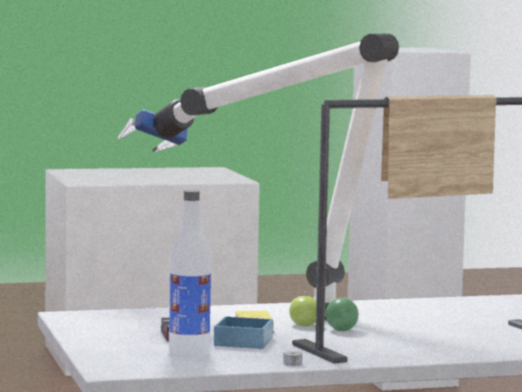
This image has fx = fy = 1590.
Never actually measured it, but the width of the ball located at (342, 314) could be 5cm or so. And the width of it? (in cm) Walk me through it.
Distance ~ 312.8 cm
Edges: (330, 302), (353, 325)
Size in pixels = sqrt((353 - 330)**2 + (325 - 302)**2) = 33 px
Actual size = distance * size in pixels / focal length = 312.8 * 33 / 1590 = 6.5 cm
